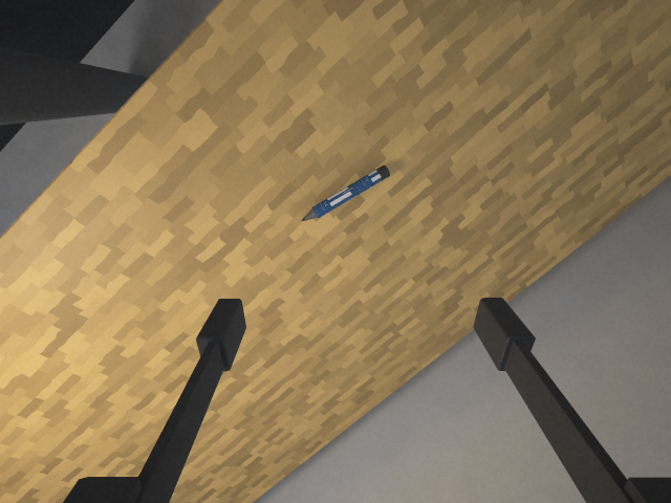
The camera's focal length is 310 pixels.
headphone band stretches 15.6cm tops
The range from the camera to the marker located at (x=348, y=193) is 38.7cm.
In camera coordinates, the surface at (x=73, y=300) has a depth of 37.9cm.
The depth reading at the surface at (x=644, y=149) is 49.2cm.
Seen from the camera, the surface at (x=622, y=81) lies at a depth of 43cm.
